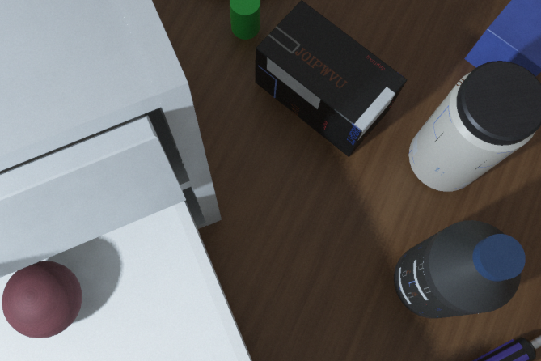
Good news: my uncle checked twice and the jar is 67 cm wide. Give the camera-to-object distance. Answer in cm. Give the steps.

67 cm can't be right, so I'll go by the picture.
Actual span ≈ 6.7 cm
Endpoints: (450, 91), (501, 160)
Apparent span = √((501 - 450)² + (160 - 91)²) = 86 px
Focal length ≈ 600 px
Depth = focal length × actual span / apparent span = 600 × 6.7 / 86 = 46.7 cm
